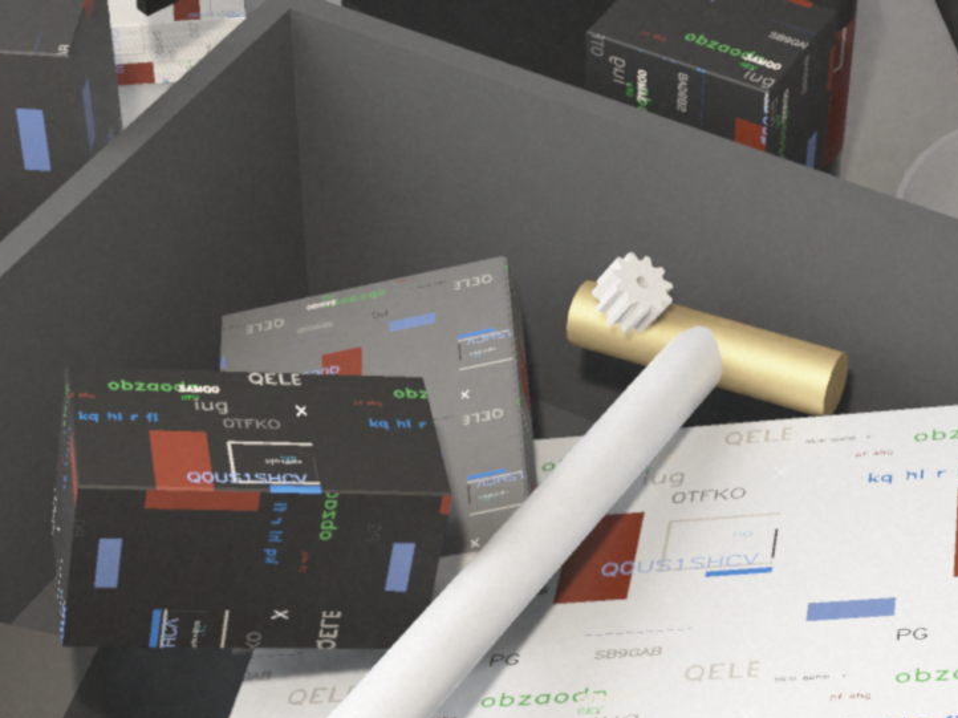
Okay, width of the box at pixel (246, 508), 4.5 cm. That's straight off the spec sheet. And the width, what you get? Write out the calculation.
True size = 4.5 cm (from the question)
So the width is 4.5 cm.
